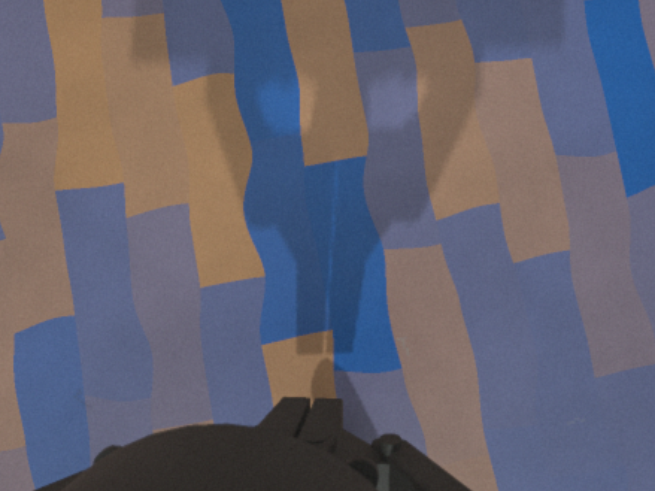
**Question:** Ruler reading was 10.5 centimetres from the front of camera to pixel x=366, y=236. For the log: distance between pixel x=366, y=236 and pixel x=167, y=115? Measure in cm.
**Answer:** 5.2

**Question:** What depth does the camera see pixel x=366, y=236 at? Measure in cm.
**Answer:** 10.5

